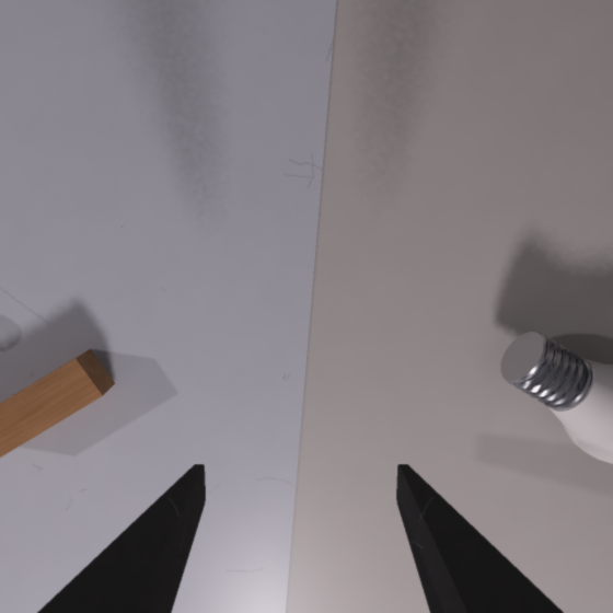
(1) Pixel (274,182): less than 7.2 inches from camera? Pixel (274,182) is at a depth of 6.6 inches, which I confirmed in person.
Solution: Yep
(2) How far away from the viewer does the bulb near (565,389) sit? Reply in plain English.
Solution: The depth is 6.3 inches.
